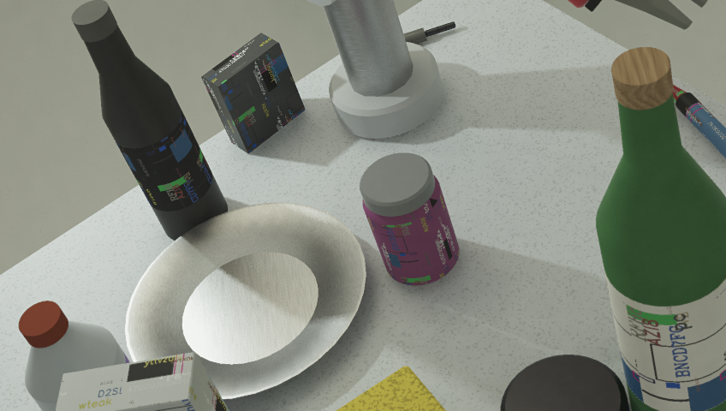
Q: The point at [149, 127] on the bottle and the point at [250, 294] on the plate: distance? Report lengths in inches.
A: 6
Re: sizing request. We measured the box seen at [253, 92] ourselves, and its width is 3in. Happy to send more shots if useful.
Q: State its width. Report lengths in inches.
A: 3
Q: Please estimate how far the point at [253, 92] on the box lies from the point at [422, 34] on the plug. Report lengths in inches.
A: 7
